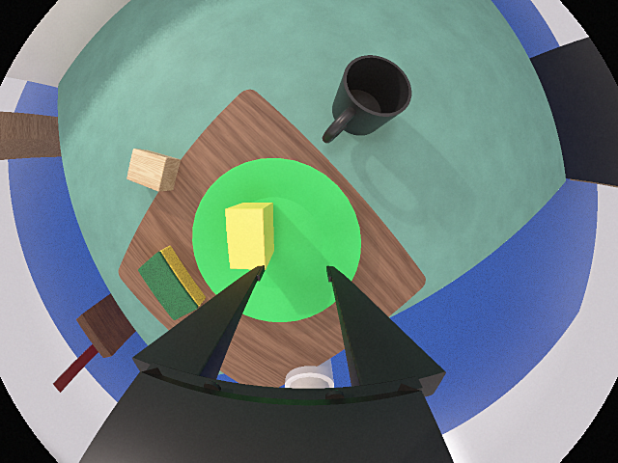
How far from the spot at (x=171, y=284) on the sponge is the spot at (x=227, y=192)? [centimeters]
~15.2 centimeters
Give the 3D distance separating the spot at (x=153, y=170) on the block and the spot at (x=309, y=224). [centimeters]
21.4 centimeters or so.
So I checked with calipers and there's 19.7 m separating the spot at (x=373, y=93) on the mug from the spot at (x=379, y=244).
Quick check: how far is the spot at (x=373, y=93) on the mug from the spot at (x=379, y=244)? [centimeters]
That 19.7 m doesn't fit this picture. I'd estimate 19.7 centimeters.
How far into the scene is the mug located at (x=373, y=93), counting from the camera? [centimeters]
Maybe 21.5 centimeters.
